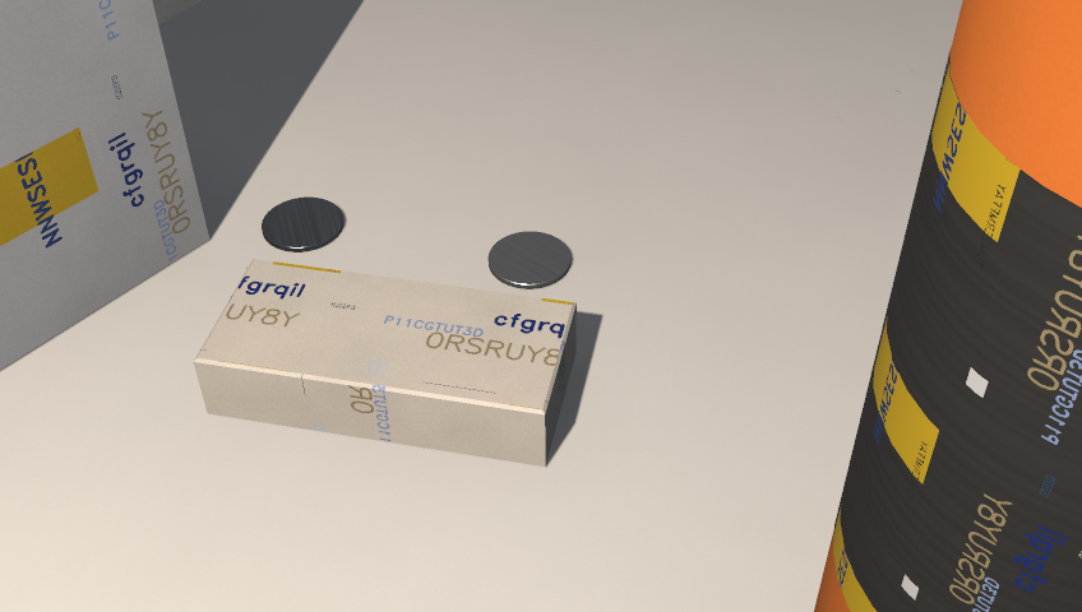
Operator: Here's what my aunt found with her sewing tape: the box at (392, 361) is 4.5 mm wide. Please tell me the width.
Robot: I think there's been a mix-up: it looks like 4.5cm, not 4.5 mm.
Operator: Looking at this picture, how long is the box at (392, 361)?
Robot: 9.4cm.
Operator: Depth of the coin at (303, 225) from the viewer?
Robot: 38.9cm.
